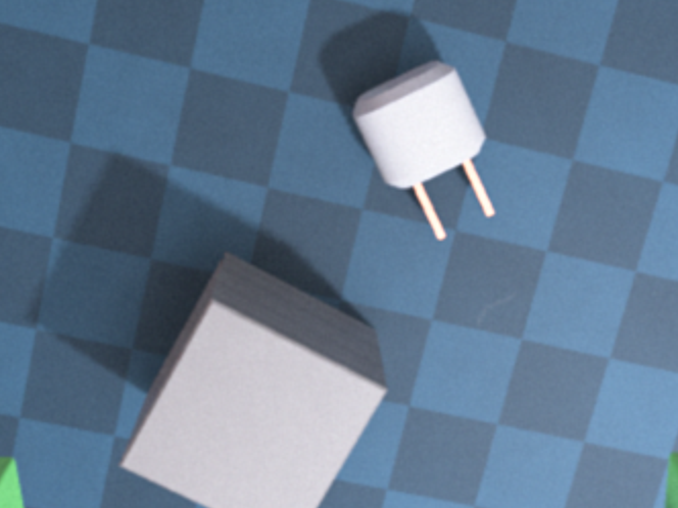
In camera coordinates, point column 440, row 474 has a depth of 28.7 cm.
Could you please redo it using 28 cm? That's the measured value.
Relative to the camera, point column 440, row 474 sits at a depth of 28 cm.
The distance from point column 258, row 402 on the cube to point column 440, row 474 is 7.1 cm.
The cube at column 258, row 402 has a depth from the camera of 23 cm.
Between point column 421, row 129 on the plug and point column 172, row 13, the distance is 6.4 cm.
